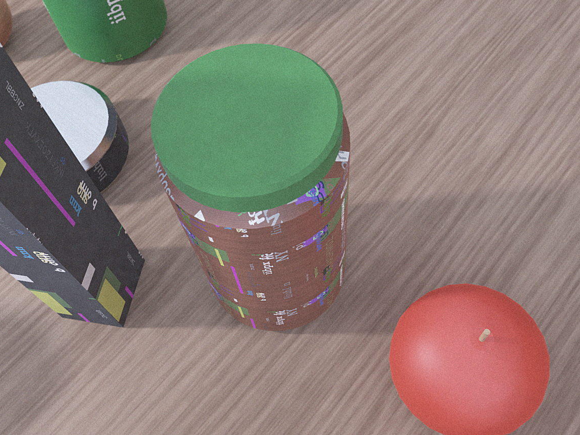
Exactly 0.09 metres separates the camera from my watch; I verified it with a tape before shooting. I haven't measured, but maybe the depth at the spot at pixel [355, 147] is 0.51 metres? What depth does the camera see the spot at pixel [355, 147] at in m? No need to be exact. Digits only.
0.39
